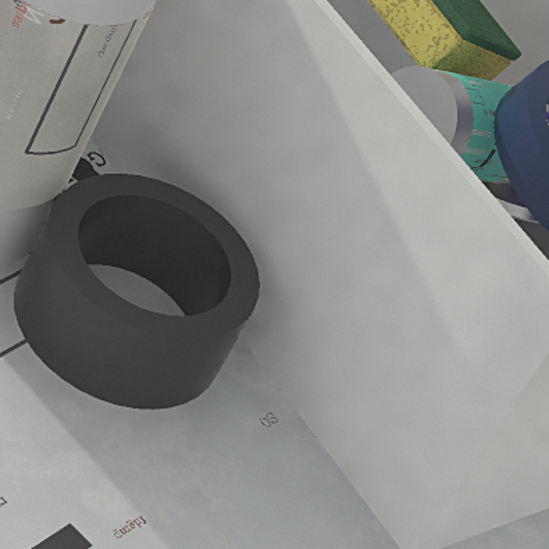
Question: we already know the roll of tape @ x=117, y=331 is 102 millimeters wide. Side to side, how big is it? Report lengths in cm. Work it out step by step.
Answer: Actual span = 10.2 cm (your figure)
There's nothing to calculate: the width is 10.2 cm.
